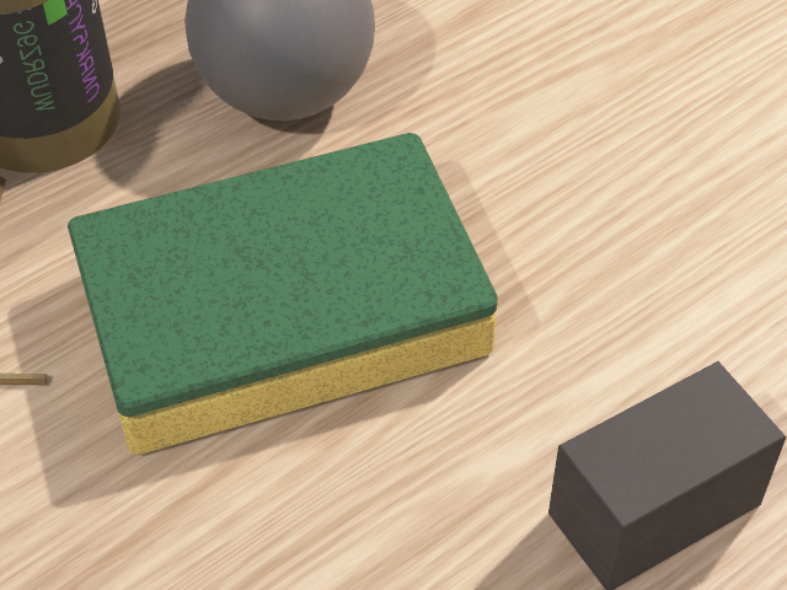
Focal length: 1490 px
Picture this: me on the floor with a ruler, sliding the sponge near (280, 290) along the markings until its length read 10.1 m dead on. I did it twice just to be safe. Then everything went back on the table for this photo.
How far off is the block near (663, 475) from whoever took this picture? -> 34.6 cm
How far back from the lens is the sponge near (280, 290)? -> 39 cm
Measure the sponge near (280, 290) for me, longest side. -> About 10.1 cm, going by the photo. Is 10.1 m a typo?
